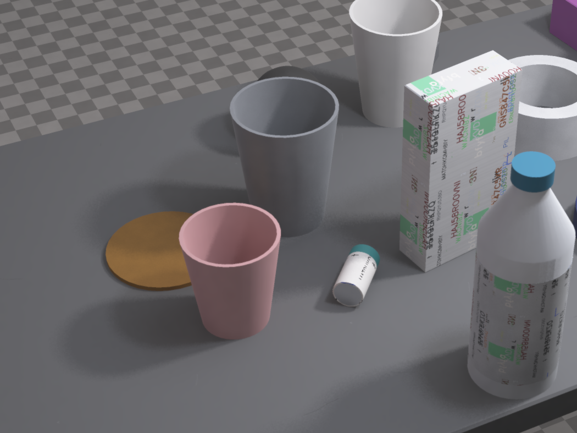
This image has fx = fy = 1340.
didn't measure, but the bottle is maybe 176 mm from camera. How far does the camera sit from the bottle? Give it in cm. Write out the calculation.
True span: about 6.8 cm
Endpoints: (474, 271), (569, 279)
Apparent span = sqrt((569 - 474)^2 + (279 - 271)^2) = 95 px
Depth = focal length * true span / apparent span = 1340 * 6.8 / 95 = 95.9 cm
